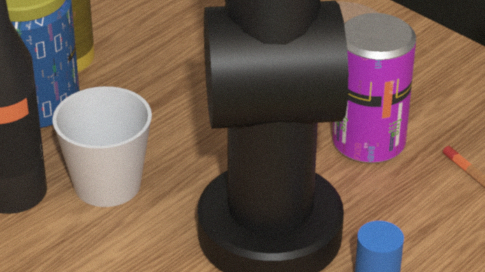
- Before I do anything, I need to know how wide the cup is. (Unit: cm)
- 7.4 cm
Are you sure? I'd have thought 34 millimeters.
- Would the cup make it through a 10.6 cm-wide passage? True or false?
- true
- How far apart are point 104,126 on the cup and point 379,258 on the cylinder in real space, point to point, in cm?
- 28 cm
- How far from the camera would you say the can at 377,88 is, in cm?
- 113.2 cm
